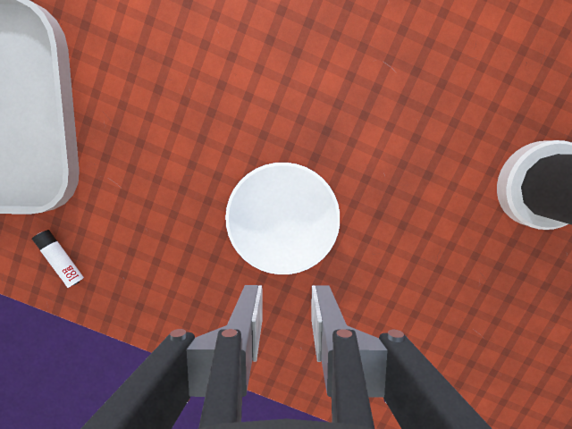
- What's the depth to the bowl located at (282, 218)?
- 38.2 centimetres
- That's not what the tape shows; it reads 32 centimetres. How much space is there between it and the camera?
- 32 centimetres
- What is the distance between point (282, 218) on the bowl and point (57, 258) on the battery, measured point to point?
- 20.7 centimetres
